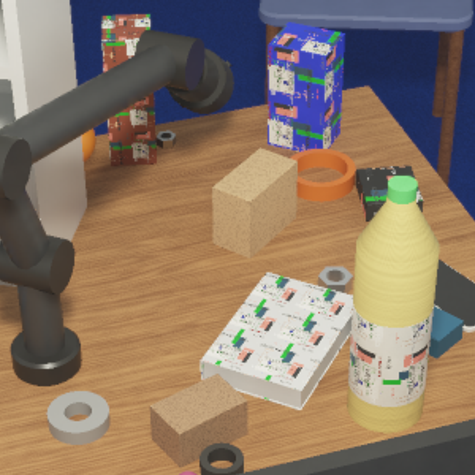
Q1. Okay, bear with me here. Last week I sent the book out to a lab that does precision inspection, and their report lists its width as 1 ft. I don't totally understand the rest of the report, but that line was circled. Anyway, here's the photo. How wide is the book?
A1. 1 ft.

